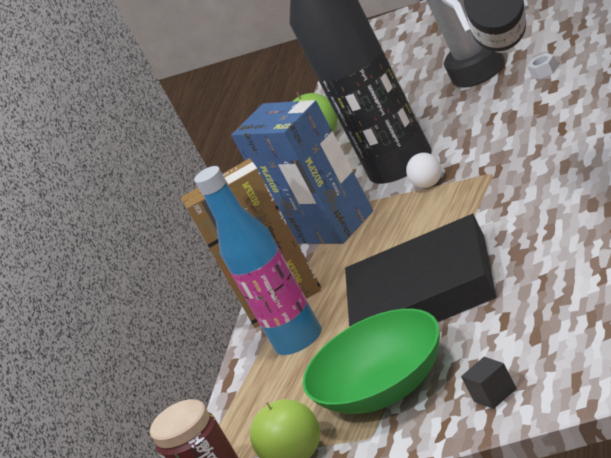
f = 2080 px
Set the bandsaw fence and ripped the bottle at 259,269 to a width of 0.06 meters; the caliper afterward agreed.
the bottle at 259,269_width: 0.06 meters
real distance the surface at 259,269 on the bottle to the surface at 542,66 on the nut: 0.57 meters
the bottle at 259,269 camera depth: 2.36 meters
